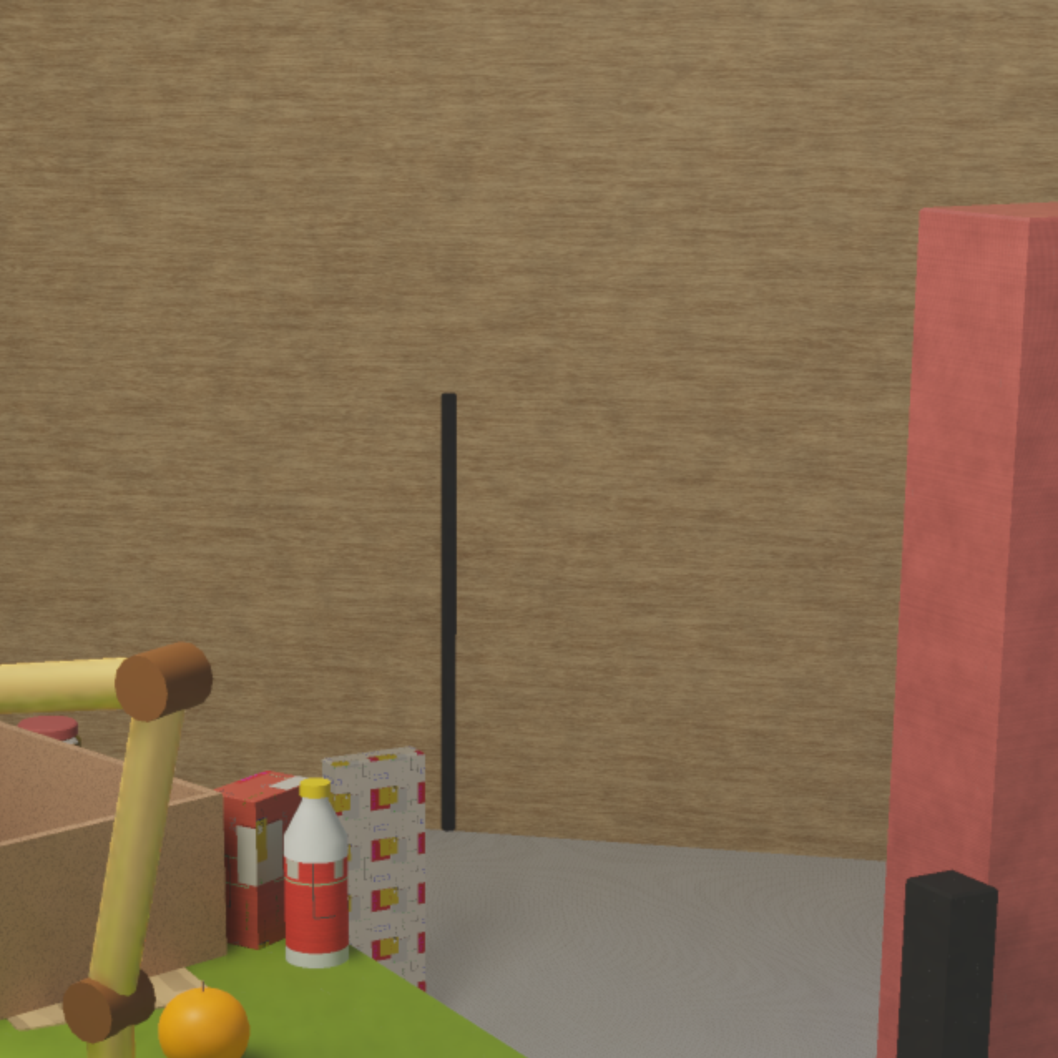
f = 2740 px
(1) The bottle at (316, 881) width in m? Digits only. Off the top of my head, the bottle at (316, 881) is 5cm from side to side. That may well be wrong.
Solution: 0.06
